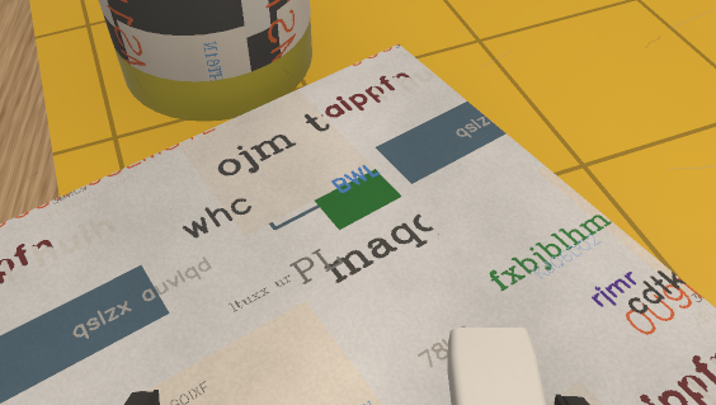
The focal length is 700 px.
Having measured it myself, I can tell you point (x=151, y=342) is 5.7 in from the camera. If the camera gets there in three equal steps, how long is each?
1.9 in
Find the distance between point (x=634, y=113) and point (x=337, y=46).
3.6 in
